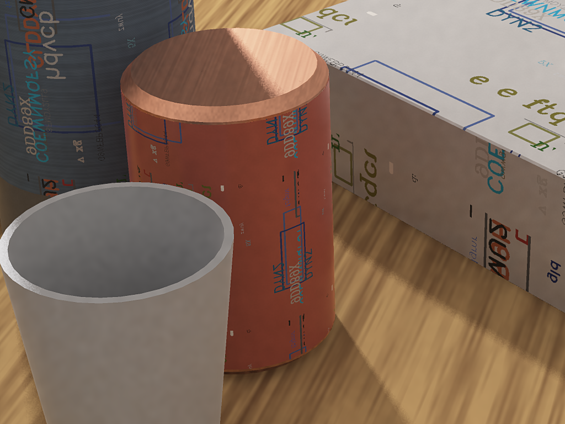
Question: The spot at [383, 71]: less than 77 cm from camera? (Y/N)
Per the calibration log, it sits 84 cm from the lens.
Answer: N

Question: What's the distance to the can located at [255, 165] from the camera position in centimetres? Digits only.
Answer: 68

